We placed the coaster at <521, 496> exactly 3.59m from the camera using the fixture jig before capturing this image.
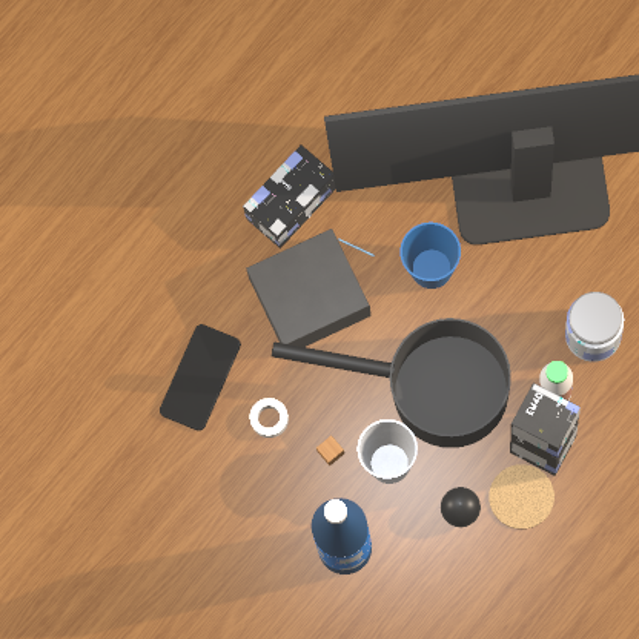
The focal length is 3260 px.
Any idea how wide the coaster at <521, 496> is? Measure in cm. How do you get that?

Depth = 359.0 cm (from the question)
Edges: (499, 474), (545, 519)
Span in the image = sqrt((545 - 499)^2 + (519 - 474)^2) = 64 px
Real span = depth * span in the image / focal length = 359.0 * 64 / 3260 = 7.0 cm
